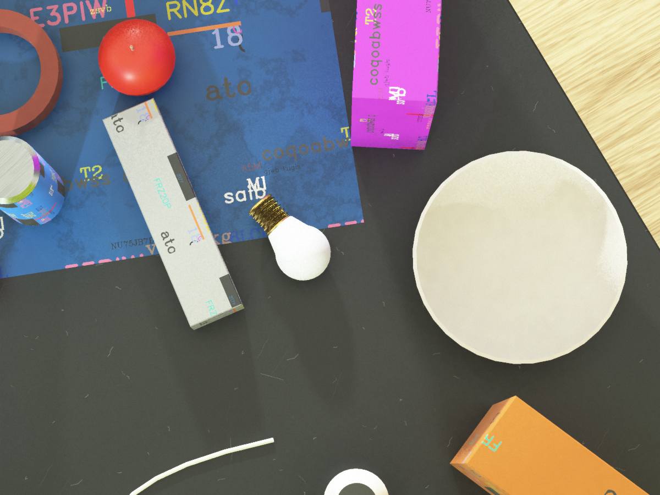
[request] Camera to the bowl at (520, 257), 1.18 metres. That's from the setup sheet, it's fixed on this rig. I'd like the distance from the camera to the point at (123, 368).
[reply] That's 1.18 metres.
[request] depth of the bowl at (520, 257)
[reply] It's 1.18 metres away.
